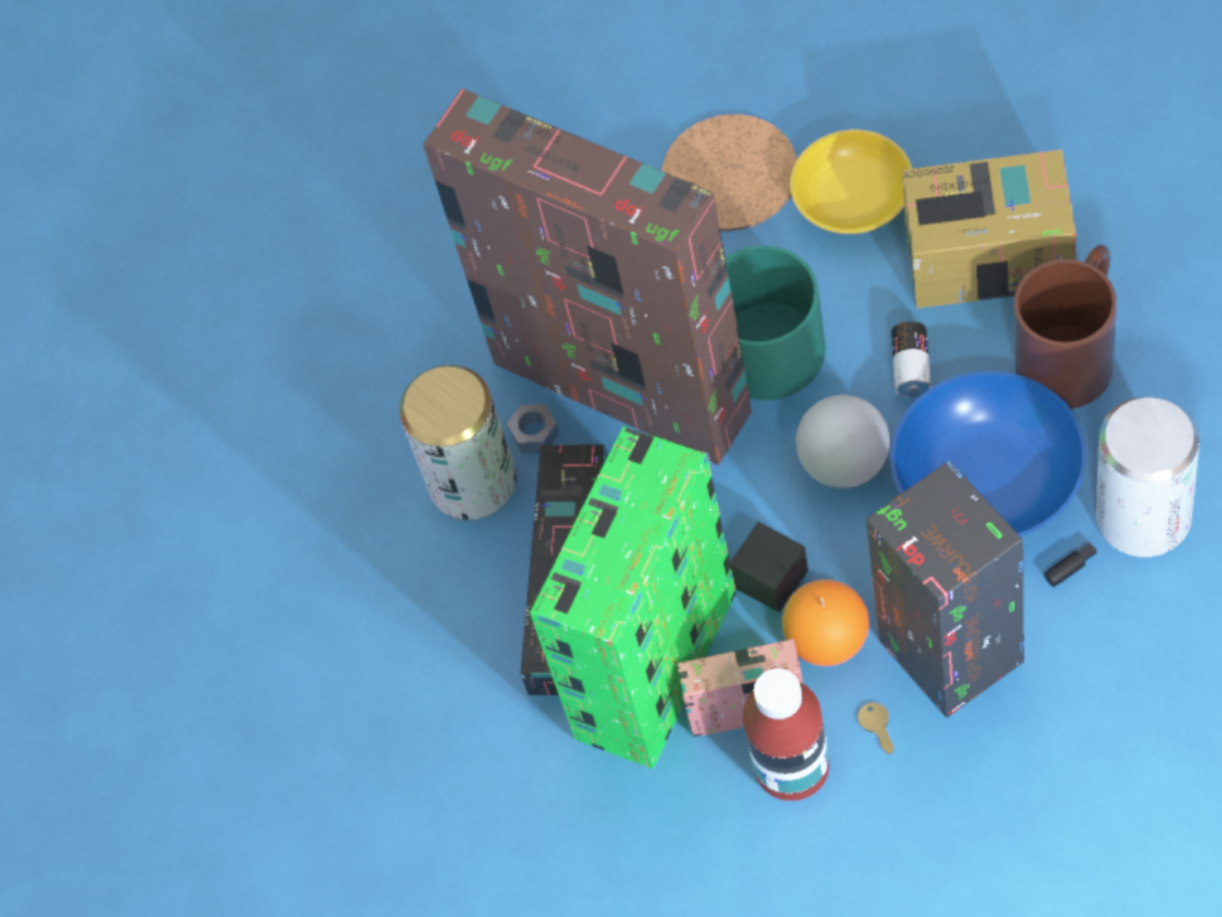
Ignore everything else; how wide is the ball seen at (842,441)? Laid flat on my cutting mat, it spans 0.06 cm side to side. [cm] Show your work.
0.06 cm can't be right, so I'll go by the picture.
Distance: about 208.7 cm
Edge pixels: (797, 442), (888, 442)
Size in pixels = 888 - 797 = 91 px
Focal length: about 2940 px
Real size = distance * size in pixels / focal length = 208.7 * 91 / 2940 = 6.5 cm
